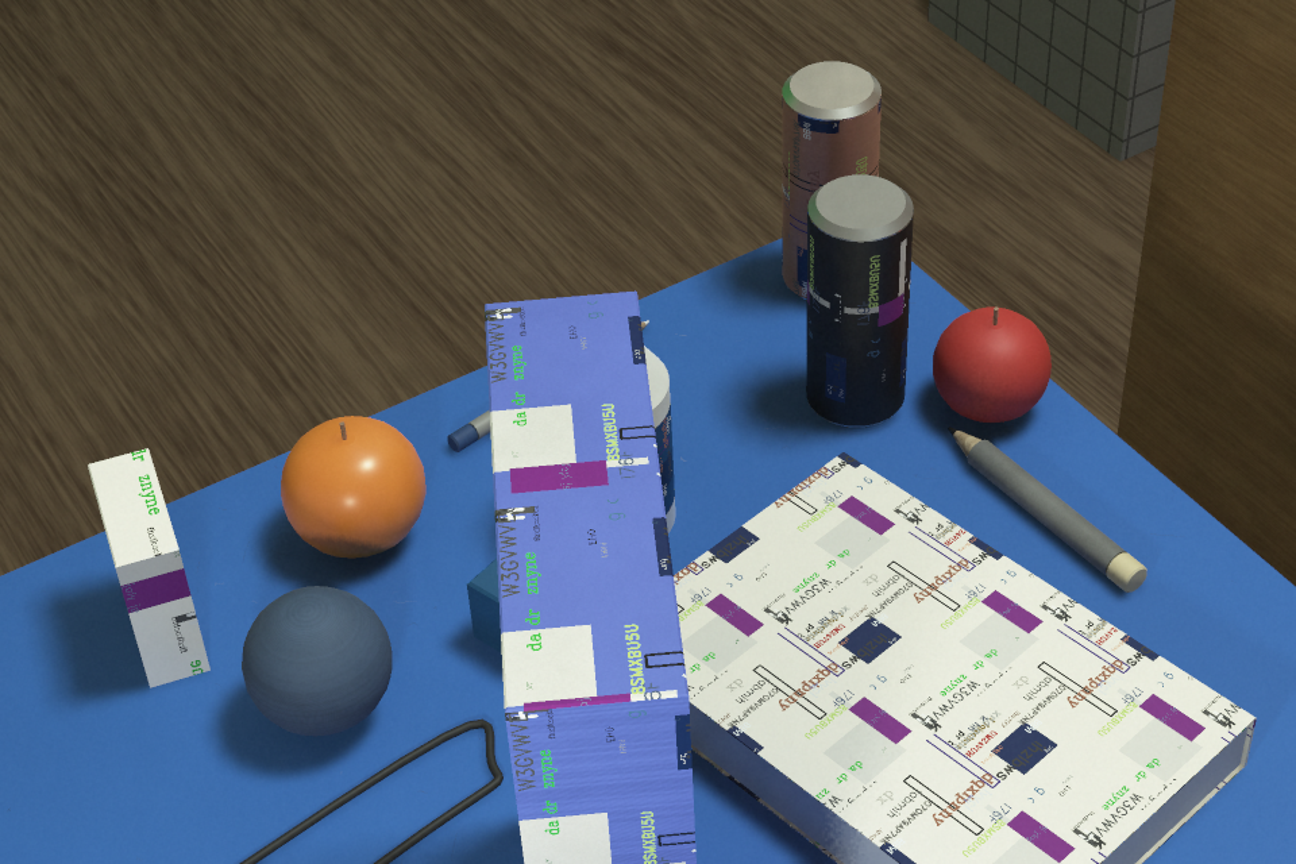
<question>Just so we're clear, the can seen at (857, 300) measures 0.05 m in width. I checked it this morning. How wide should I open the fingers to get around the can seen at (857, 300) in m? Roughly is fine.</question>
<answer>The answer is 0.05 m.</answer>
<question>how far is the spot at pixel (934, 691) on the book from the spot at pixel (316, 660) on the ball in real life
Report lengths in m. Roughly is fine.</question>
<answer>I get 0.27 m.</answer>
